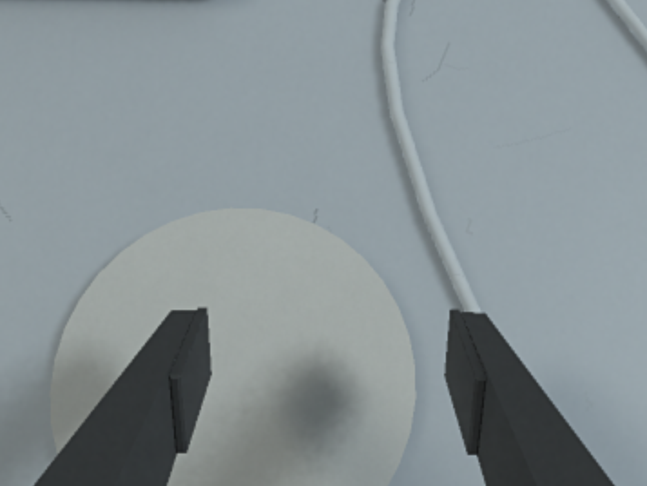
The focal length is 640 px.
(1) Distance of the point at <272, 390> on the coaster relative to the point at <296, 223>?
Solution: About 4.4cm
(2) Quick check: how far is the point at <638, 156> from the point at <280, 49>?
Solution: About 10.9cm
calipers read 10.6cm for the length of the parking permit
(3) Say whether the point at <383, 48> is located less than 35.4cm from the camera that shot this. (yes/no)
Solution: Yes
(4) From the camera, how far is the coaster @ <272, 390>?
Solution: About 16.1cm
